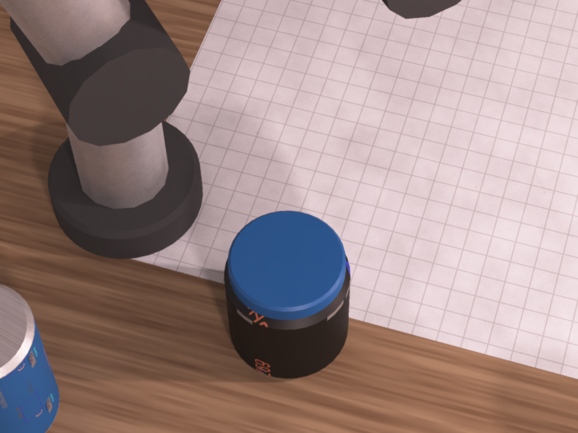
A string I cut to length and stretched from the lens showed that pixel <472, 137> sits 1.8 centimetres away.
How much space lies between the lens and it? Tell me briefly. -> Roughly 107.4 centimetres. The 1.8 centimetres figure must have the wrong number or unit.
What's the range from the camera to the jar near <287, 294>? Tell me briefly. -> It's 88.9 centimetres away.
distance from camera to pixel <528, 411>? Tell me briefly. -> The depth is 94.8 centimetres.
